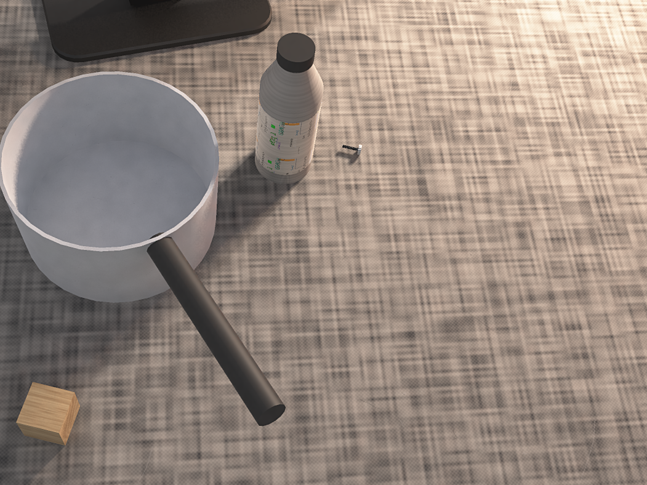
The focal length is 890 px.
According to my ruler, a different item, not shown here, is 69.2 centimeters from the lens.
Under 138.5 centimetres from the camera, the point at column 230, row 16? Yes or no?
yes
